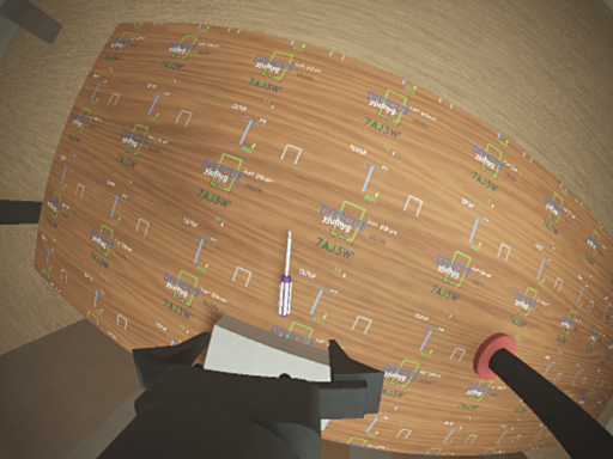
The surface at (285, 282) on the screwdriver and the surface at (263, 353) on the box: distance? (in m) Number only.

0.101

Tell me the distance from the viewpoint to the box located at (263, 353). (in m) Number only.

0.321

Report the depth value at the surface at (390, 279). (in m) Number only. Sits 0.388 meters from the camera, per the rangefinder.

0.388

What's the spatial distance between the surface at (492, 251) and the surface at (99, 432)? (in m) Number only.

0.924

